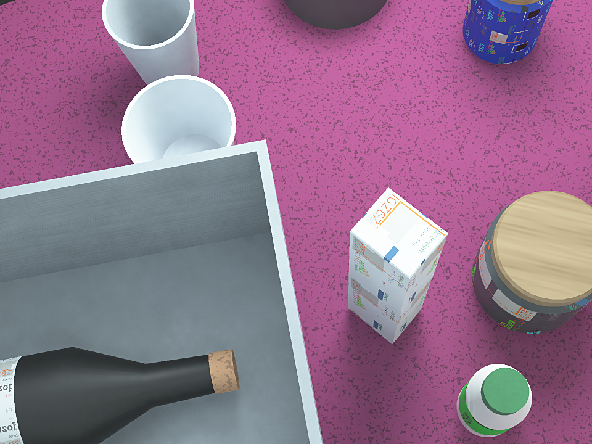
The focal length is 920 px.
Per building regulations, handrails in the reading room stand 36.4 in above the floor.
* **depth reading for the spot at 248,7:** 32.2 in
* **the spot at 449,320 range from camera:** 28.4 in
